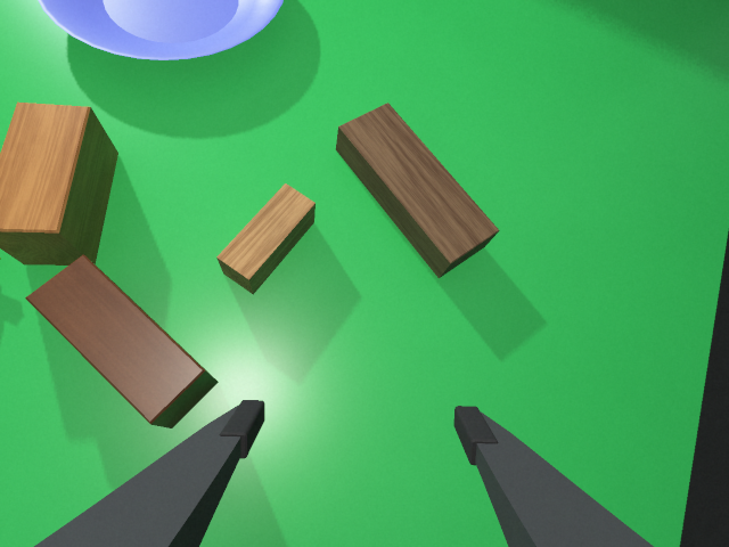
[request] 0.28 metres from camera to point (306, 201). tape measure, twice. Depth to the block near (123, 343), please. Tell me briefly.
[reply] 0.22 metres from the camera.
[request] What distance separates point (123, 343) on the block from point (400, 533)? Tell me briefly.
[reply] 0.18 metres
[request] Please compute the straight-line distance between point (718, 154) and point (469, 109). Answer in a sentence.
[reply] It comes to 0.23 metres.
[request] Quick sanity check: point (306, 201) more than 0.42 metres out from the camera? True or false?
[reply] false
